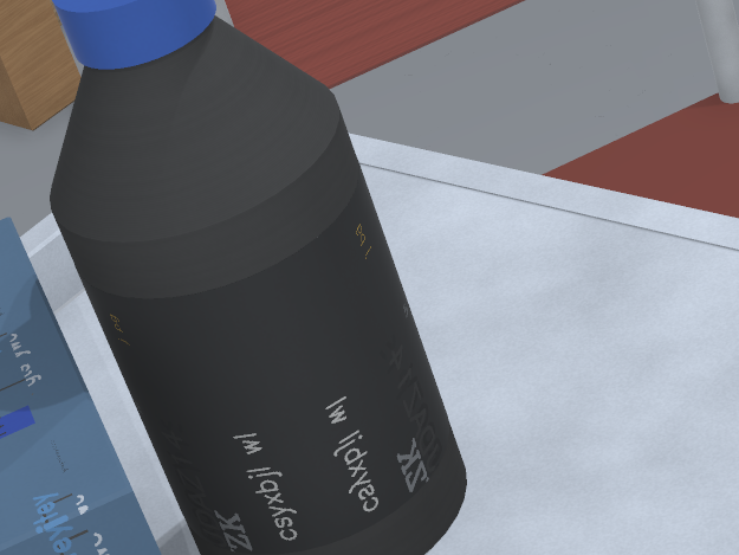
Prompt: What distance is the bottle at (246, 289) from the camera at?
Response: ~19.4 inches

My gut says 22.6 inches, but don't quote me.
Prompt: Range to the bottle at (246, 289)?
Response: ~19.4 inches

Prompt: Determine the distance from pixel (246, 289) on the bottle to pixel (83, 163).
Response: ~1.6 inches

